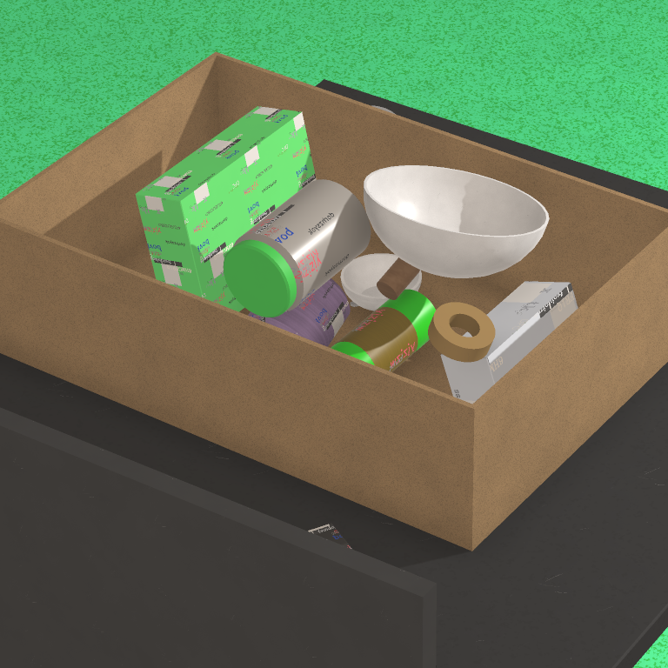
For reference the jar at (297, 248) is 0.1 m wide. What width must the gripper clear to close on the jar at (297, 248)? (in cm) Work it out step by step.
True size ≈ 10.0 cm (your figure)
So the width is 10.0 cm.
